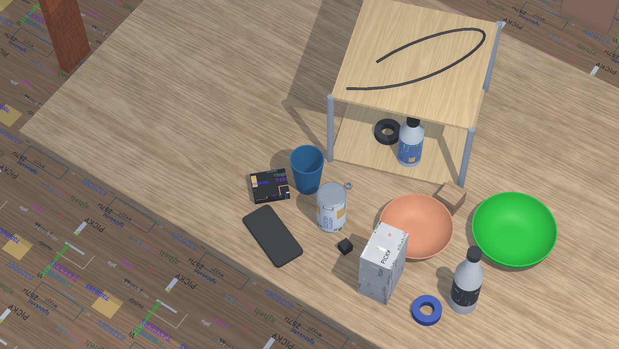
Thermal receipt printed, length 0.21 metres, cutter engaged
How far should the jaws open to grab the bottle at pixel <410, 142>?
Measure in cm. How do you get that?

Depth ≈ 253.8 cm
Edge pixels: (398, 140), (422, 143)
Span in pixels = √((422 − 398)² + (143 − 140)²) = 24 px
Focal length ≈ 1120 px
Actual span = depth × span in pixels / focal length = 253.8 × 24 / 1120 = 5.4 cm
